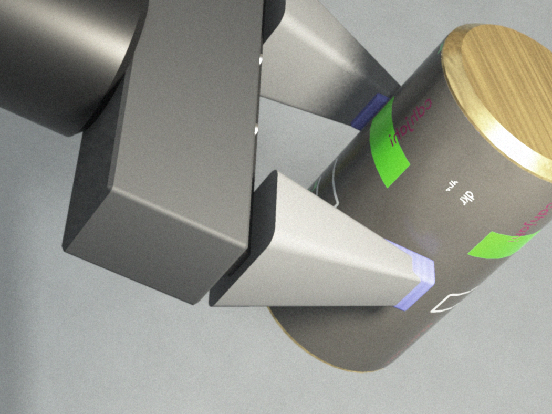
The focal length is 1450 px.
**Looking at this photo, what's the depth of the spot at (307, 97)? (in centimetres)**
51.2 cm

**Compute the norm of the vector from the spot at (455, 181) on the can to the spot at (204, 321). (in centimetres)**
111.3 cm

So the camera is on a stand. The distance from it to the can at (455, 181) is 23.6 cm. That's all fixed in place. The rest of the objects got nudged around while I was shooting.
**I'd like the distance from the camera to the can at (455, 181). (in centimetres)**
23.6 cm

